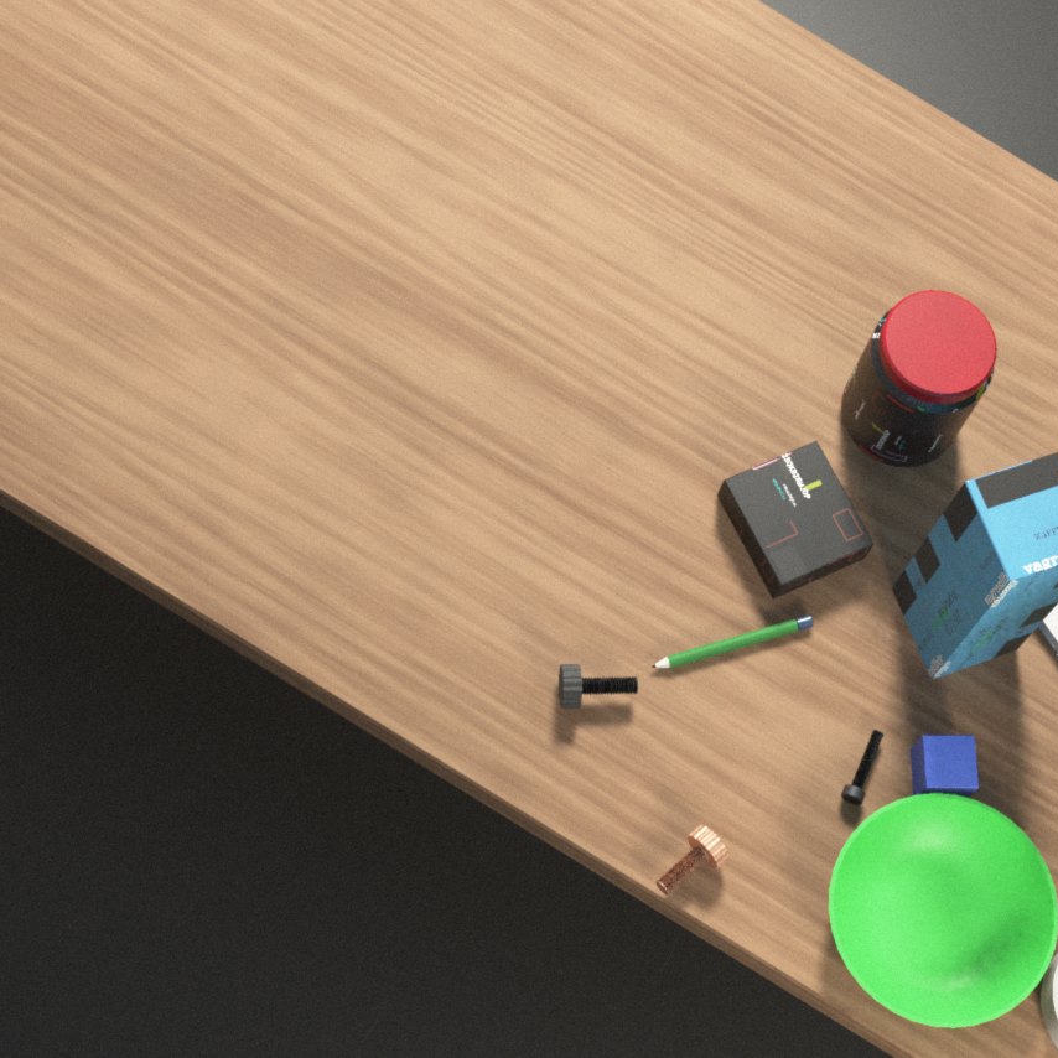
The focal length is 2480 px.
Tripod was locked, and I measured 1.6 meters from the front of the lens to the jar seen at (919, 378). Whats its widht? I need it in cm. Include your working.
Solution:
Depth ≈ 160.0 cm (given)
Endpoints: (866, 347), (971, 410)
Apparent span = √((971 − 866)² + (410 − 347)²) = 122 px
Actual span = depth × apparent span / focal length = 160.0 × 122 / 2480 = 7.9 cm
